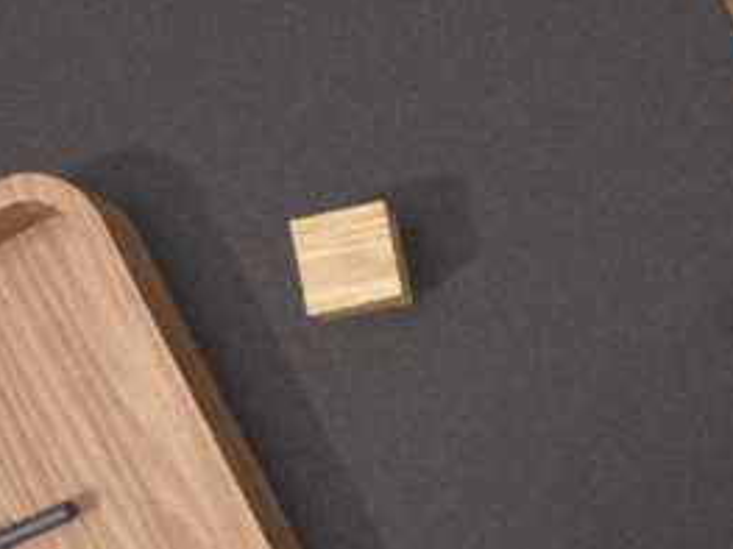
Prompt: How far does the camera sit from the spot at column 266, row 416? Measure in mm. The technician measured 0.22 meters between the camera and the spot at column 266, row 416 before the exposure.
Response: 220

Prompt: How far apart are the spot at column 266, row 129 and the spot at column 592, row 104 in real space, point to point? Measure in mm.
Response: 79

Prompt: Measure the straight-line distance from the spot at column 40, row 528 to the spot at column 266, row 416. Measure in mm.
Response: 57

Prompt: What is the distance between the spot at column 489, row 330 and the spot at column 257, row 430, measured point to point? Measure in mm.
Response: 60

